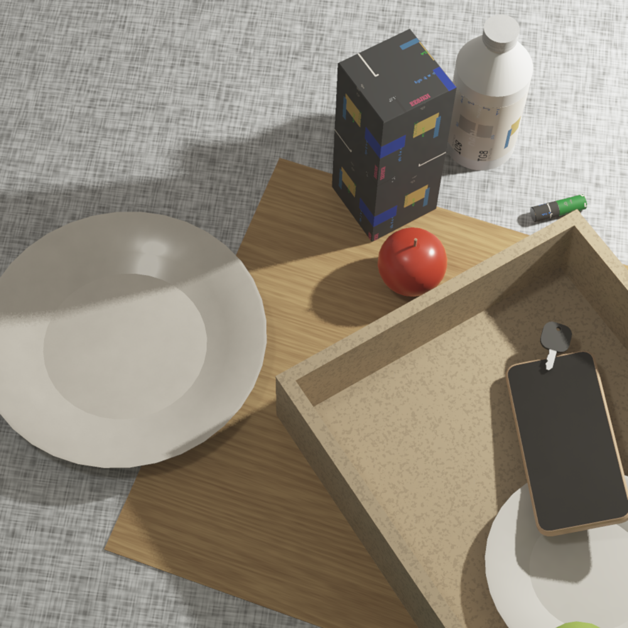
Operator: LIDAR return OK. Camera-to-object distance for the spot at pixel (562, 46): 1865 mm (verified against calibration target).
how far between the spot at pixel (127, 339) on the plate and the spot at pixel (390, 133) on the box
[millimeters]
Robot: 384
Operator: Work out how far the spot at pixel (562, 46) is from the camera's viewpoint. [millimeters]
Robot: 1865
